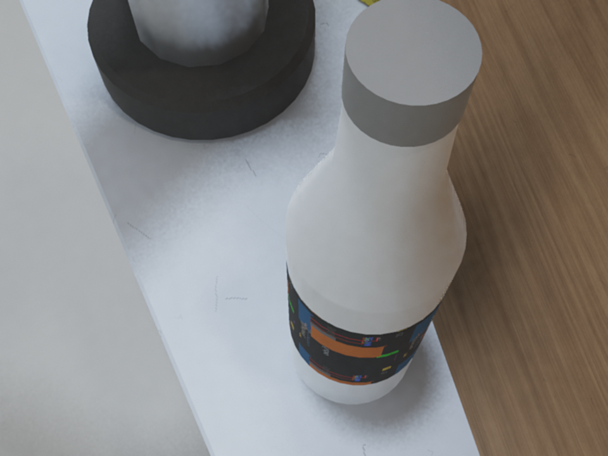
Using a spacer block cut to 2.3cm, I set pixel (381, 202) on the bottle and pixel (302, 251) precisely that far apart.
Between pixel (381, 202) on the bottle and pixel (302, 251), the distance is 2.3cm.
